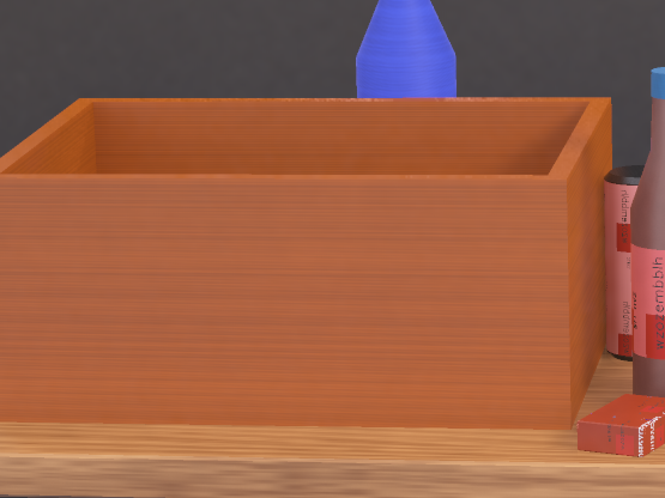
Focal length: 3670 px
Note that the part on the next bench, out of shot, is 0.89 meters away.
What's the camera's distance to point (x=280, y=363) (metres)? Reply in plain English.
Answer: The camera sees point (x=280, y=363) at a depth of 2.46 meters.
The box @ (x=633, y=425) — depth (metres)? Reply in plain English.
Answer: The box @ (x=633, y=425) sits 2.37 meters from the camera.
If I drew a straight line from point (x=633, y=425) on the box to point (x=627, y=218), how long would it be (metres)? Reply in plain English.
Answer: The distance from point (x=633, y=425) on the box to point (x=627, y=218) is 0.26 meters.
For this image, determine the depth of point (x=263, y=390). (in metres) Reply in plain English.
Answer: Relative to the camera, point (x=263, y=390) sits at a depth of 2.47 meters.
